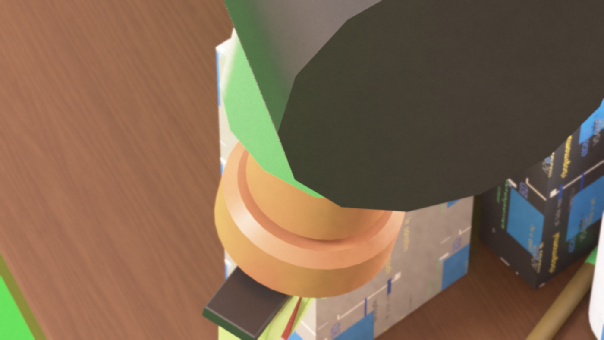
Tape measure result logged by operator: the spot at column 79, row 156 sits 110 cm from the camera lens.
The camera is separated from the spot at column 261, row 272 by 72.9 cm.
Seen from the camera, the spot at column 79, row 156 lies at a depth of 110 cm.
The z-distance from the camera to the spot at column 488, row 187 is 65.7 cm.
